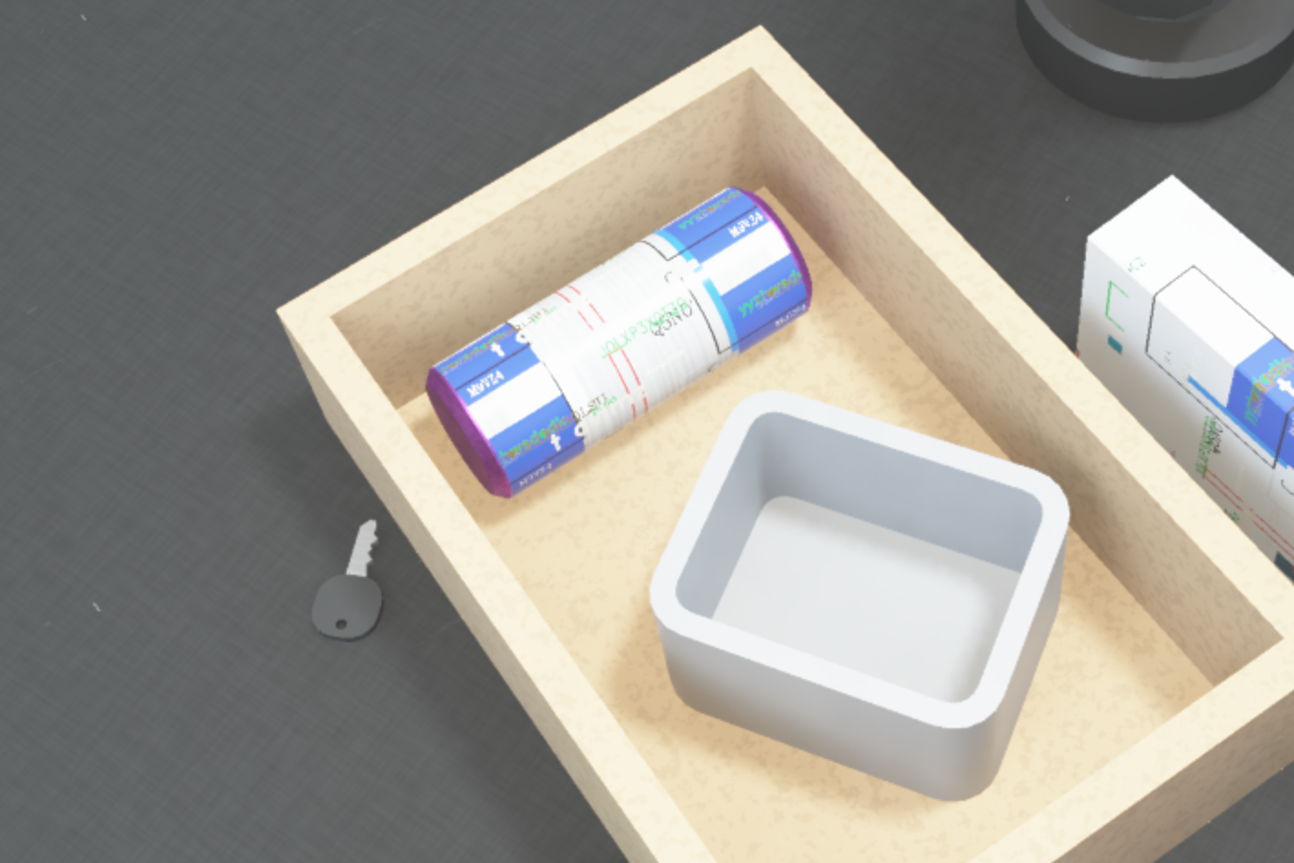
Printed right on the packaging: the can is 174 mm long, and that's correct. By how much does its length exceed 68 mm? 106 mm
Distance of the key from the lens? 973 mm
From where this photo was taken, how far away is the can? 956 mm
